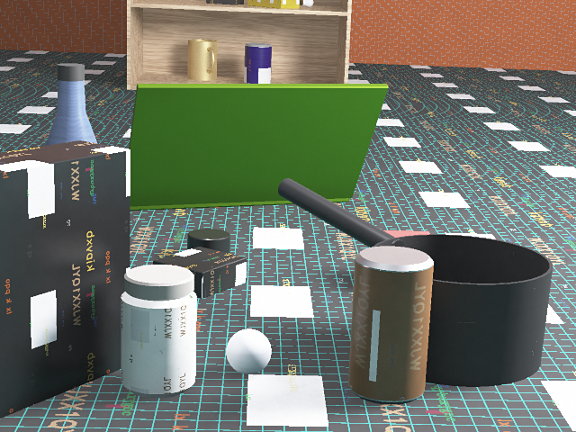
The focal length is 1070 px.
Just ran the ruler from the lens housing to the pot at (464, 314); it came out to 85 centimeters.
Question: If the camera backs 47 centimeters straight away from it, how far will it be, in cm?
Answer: It works out to 132 centimeters.

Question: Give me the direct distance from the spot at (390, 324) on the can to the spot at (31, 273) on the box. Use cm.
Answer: I get 26.6 centimeters.

